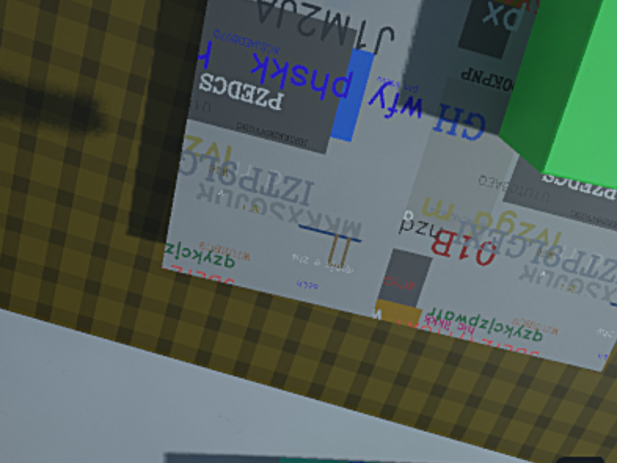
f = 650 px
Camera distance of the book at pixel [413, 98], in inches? about 7.5 inches
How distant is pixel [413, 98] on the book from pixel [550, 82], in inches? about 1.7 inches
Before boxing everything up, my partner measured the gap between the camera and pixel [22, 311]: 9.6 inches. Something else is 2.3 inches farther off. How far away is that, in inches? 11.9 inches
